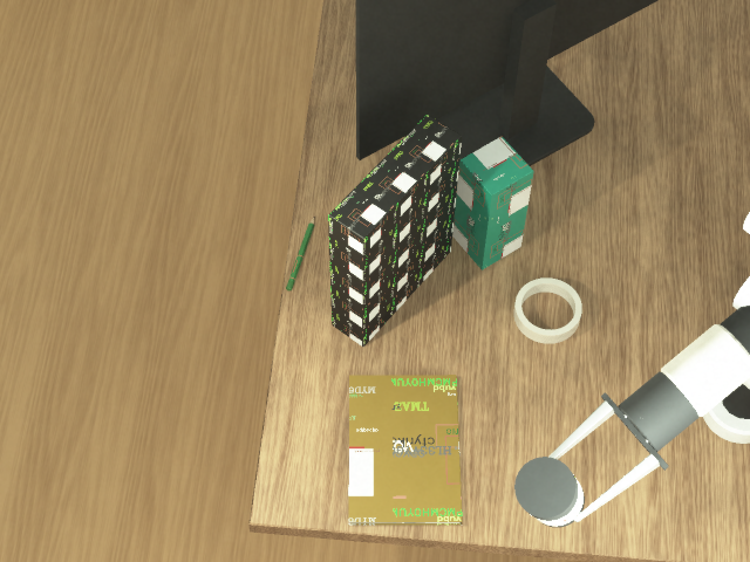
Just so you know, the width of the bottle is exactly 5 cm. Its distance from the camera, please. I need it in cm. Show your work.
Actual size = 5.0 cm (as stated)
Edge pixels: (529, 513), (570, 472)
Size in the image = √((570 − 529)² + (513 − 472)²) = 58 px
Focal length ≈ 1490 px
Depth = focal length × actual size ÷ size in the image = 1490 × 5.0 ÷ 58 = 128.4 cm
